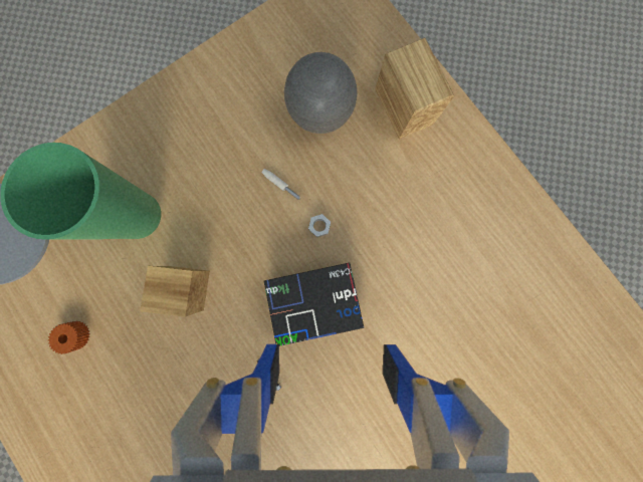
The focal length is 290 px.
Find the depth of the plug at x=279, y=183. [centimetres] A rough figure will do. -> 29 centimetres
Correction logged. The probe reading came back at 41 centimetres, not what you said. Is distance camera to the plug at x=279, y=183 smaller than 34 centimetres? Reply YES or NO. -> NO
